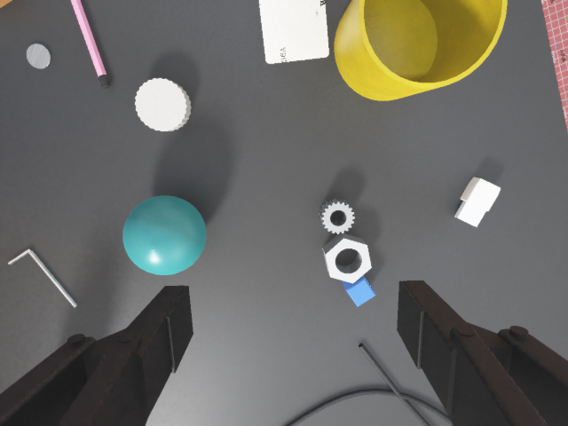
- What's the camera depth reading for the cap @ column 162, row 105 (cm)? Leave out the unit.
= 29.7
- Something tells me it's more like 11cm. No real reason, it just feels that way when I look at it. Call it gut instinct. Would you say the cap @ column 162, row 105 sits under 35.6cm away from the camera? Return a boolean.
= true
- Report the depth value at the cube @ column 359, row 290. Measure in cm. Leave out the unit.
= 33.3
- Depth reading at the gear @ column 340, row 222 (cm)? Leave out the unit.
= 32.8
